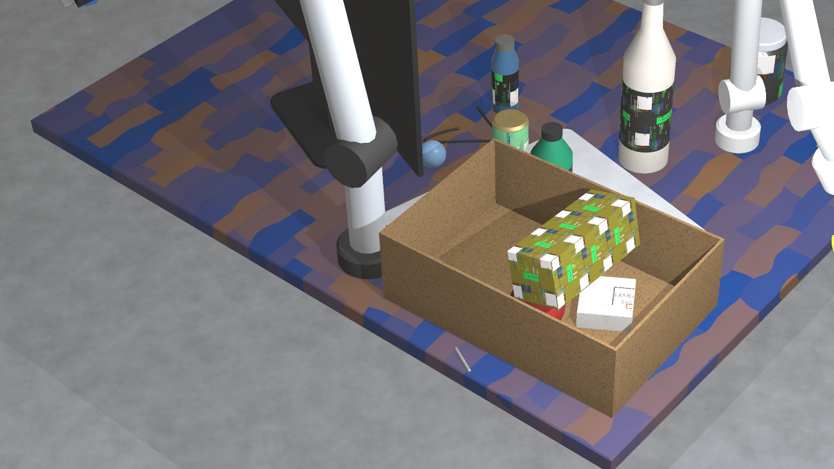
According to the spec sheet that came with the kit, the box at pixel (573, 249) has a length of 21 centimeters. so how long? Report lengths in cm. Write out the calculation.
Physical size ≈ 21.0 cm (from the question)
So the length is 21.0 cm.
